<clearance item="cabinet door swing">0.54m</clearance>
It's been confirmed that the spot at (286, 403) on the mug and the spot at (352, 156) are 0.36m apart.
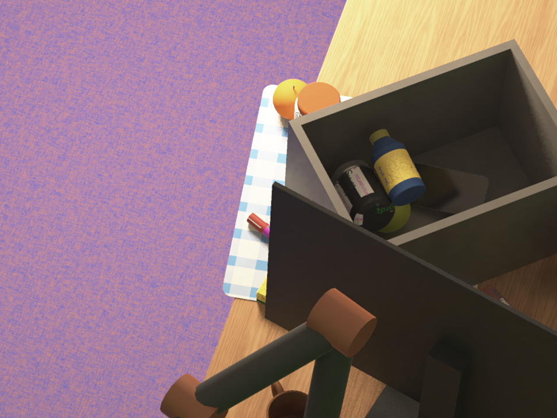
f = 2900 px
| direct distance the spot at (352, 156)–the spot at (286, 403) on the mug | 0.36m |
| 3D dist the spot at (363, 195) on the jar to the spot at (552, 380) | 0.44m |
